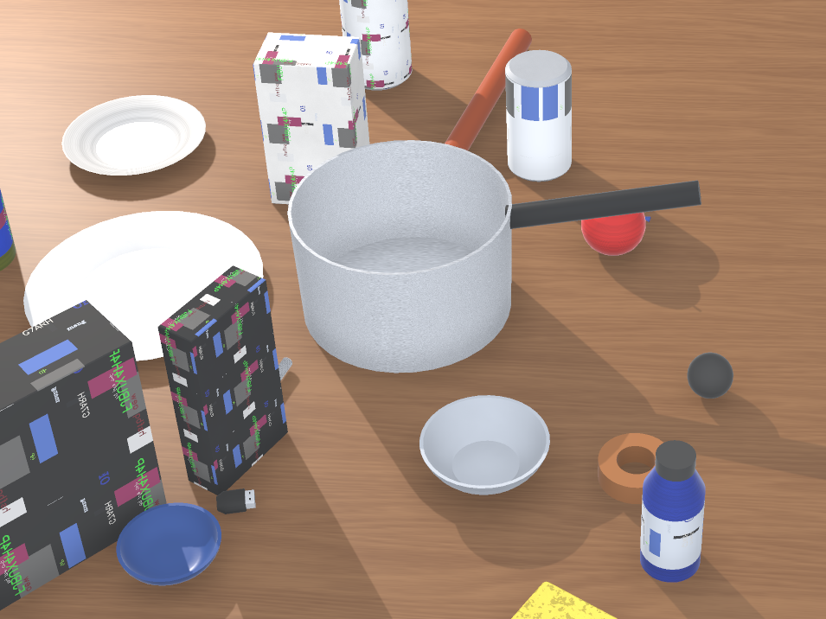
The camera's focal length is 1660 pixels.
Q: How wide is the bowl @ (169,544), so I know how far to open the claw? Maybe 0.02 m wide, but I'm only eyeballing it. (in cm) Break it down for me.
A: Distance from the camera ≈ 130.1 cm
Endpoints: (119, 560), (220, 527)
Span in the image = √((220 - 119)² + (560 - 527)²) = 106 px
True span = distance from the camera · span in the image / focal length = 130.1 · 106 / 1660 = 8.3 cm
